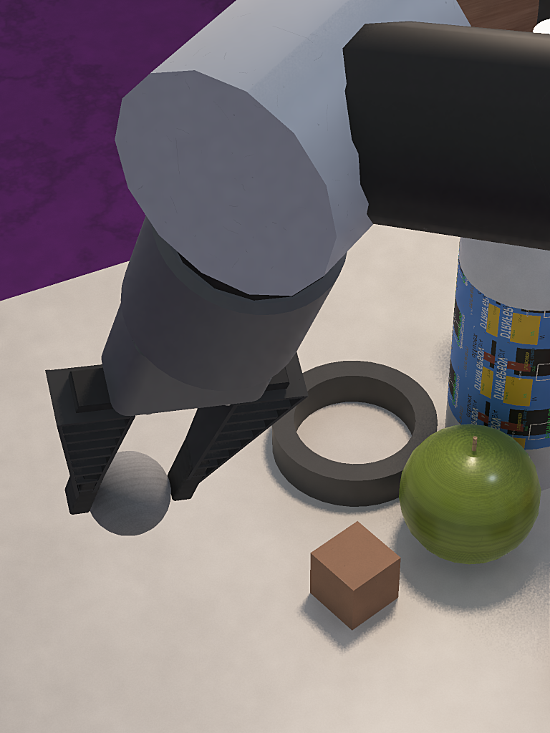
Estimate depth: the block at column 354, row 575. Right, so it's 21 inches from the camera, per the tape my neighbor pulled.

21 inches.

